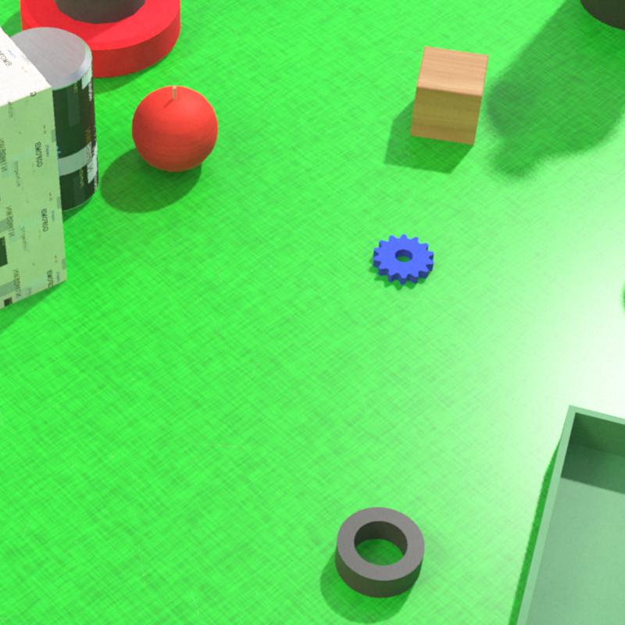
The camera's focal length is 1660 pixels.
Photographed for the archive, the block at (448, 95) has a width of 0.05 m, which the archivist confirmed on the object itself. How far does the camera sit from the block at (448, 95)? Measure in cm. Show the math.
Actual size ≈ 5.0 cm, as given
Edges: (415, 90), (481, 100)
Apparent size = √((481 − 415)² + (100 − 90)²) = 67 px
Distance from the camera = focal length × actual size / apparent size = 1660 × 5.0 / 67 = 123.9 cm
